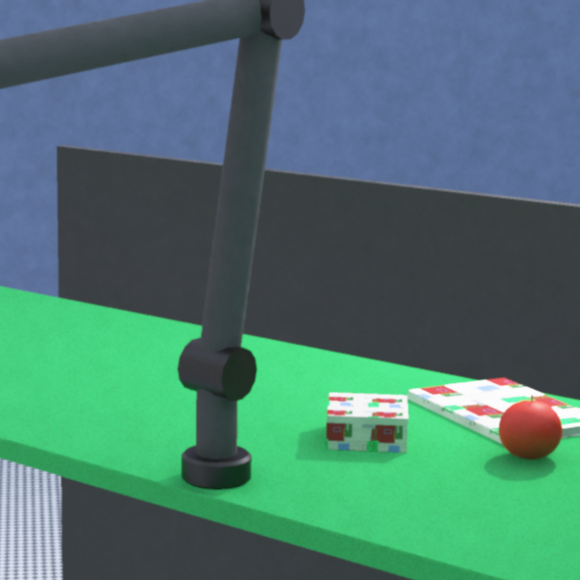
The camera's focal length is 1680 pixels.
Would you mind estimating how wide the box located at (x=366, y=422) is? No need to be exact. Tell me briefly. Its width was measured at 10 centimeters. 10 centimeters
